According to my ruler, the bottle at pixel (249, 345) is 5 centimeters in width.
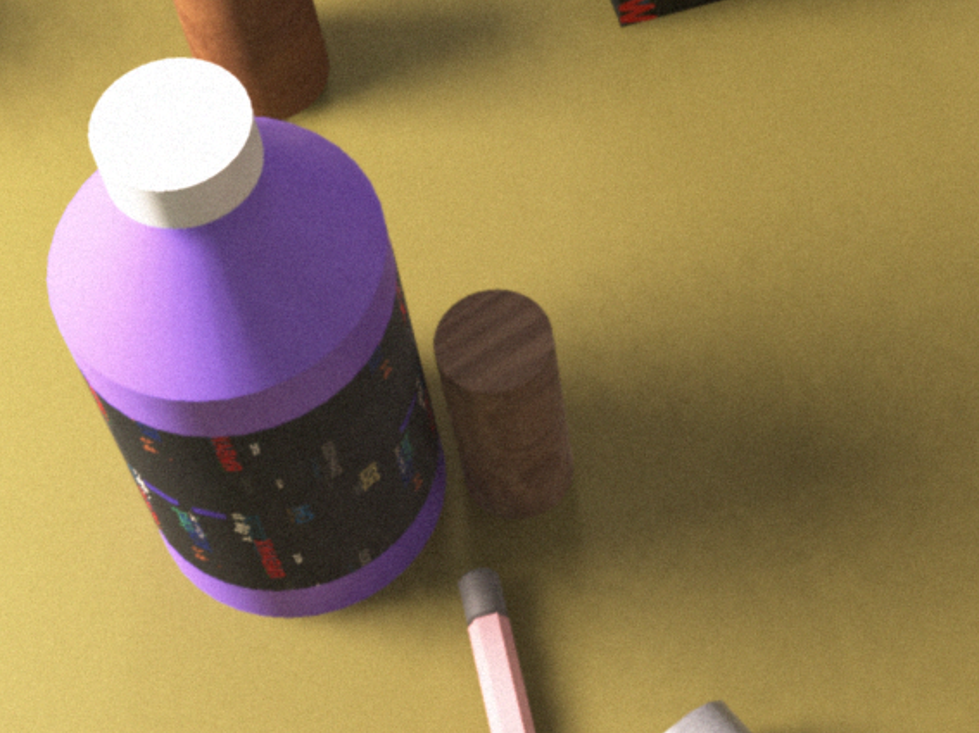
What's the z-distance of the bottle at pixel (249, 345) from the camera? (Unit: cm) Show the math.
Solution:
Physical size ≈ 5.0 cm (as stated)
Opposite edges: (99, 406), (397, 264)
Size in pixels = √((397 − 99)² + (406 − 264)²) = 330 px
Focal length ≈ 2430 px
Depth = focal length × physical size ÷ size in pixels = 2430 × 5.0 ÷ 330 = 36.8 cm
